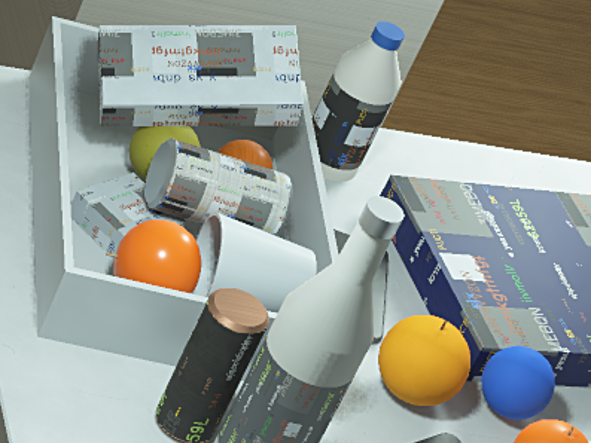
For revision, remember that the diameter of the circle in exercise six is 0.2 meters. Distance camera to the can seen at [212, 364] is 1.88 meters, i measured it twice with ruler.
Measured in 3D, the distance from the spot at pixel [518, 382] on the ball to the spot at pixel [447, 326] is 0.08 meters.
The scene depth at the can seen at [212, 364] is 1.88 meters.
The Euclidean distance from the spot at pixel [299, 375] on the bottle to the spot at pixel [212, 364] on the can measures 0.1 meters.
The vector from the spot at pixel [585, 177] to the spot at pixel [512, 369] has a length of 0.48 meters.
